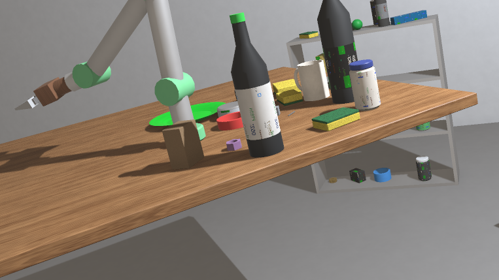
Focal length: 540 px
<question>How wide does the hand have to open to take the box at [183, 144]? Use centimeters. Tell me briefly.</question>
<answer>About 7.3 cm across.</answer>
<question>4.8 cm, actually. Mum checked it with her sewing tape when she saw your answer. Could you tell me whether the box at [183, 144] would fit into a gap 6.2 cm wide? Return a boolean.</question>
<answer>true</answer>
